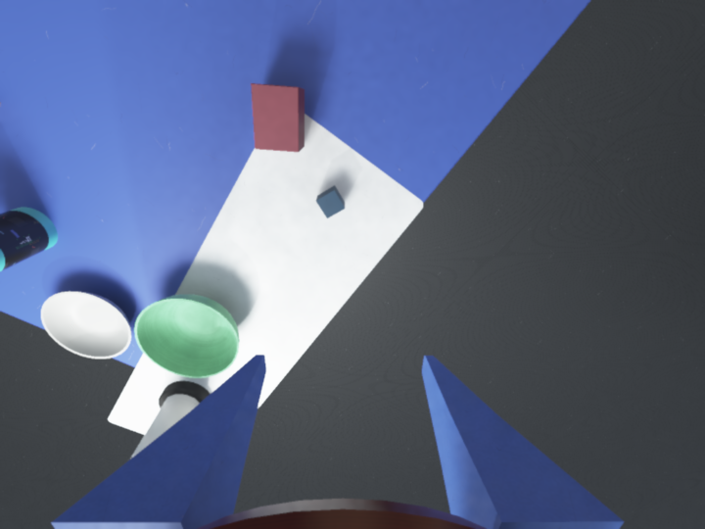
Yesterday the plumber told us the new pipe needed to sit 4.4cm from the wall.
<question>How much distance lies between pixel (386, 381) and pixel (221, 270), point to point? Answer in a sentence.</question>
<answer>A string stretched from pixel (386, 381) to pixel (221, 270) would measure 136.9cm.</answer>
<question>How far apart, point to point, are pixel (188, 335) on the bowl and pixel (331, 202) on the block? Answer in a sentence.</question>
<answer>Pixel (188, 335) on the bowl and pixel (331, 202) on the block are 33.3cm apart.</answer>
